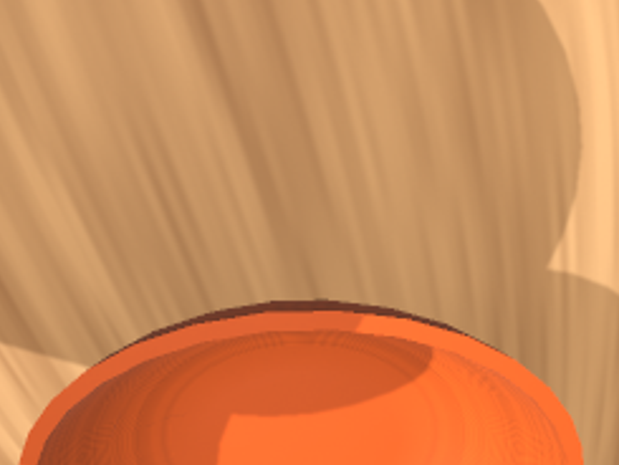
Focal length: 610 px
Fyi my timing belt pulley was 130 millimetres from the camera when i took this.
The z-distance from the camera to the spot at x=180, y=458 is 124 millimetres.
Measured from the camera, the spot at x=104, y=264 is 105 millimetres away.
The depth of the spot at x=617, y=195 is 103 millimetres.
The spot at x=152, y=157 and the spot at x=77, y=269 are 27 millimetres apart.
